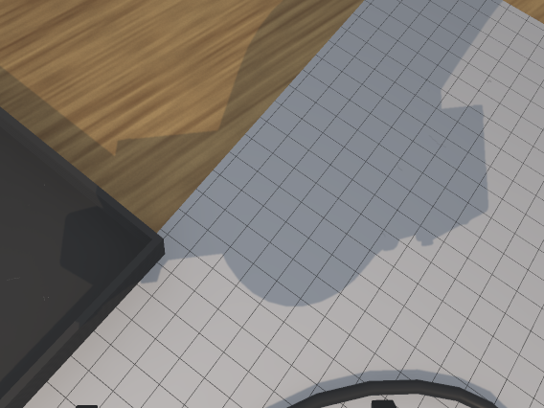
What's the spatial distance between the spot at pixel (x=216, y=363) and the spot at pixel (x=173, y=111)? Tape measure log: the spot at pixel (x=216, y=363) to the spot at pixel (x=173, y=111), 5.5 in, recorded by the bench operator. It comes to 5.5 in.
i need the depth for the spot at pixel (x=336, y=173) 12.3 in.
